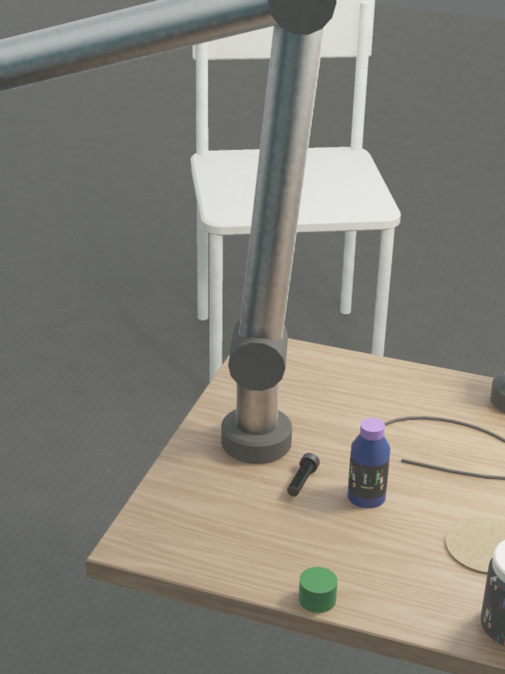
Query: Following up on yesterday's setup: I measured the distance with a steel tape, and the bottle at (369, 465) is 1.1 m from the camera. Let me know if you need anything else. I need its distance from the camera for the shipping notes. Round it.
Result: 1.1 m
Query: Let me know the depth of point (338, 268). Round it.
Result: about 2.5 m
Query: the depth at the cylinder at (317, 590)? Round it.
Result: about 1 m
